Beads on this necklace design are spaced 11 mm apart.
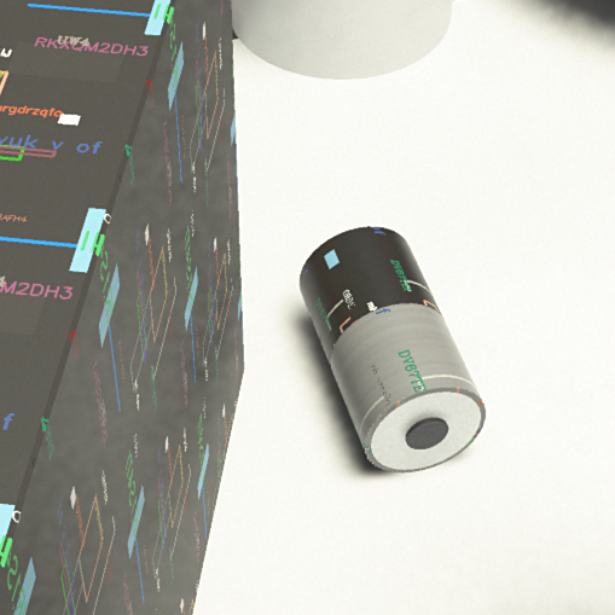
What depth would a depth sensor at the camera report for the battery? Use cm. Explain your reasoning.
Actual span ≈ 3.2 cm
Opposite edges: (335, 374), (445, 322)
Span in the image = √((445 - 335)² + (374 - 322)²) = 122 px
Focal length ≈ 1680 px
Distance = focal length · actual span / span in the image = 1680 · 3.2 / 122 = 44.1 cm
